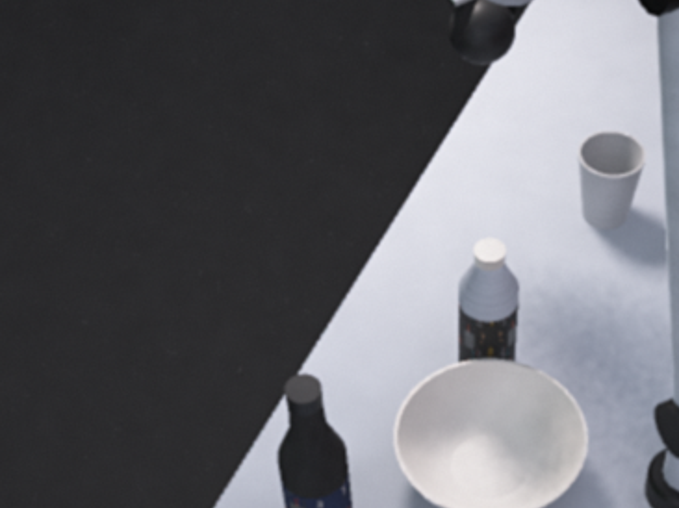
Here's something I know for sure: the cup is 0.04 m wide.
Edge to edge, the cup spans 0.04 m.
